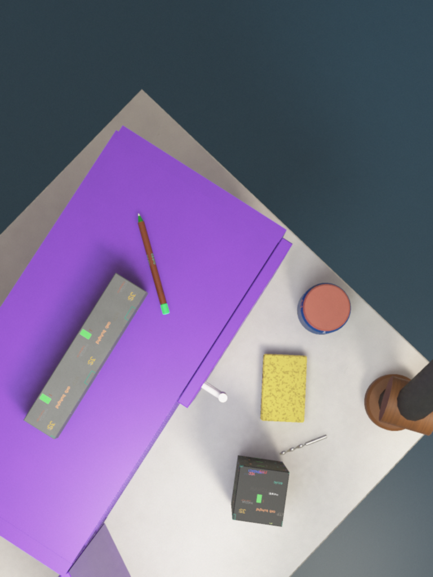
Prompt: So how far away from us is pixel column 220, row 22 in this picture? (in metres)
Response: 2.87

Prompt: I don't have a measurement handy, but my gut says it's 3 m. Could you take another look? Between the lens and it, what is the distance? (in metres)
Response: 2.87

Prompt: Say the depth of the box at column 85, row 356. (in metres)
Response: 1.43

